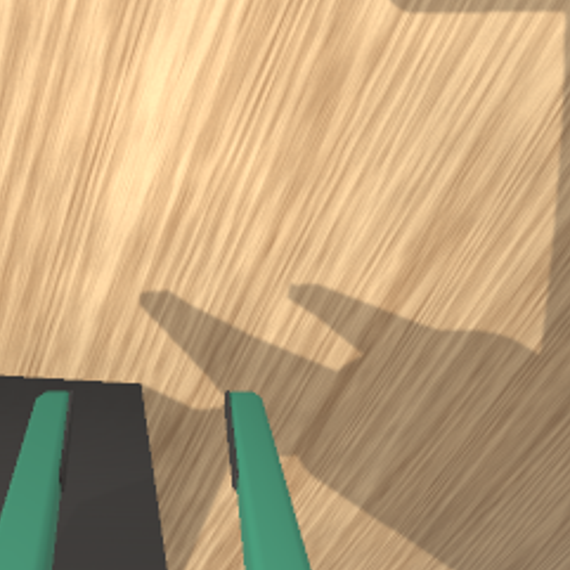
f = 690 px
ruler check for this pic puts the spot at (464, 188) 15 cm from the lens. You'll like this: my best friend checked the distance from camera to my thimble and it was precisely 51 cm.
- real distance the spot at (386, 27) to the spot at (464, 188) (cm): 4.2
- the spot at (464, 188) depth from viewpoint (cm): 15
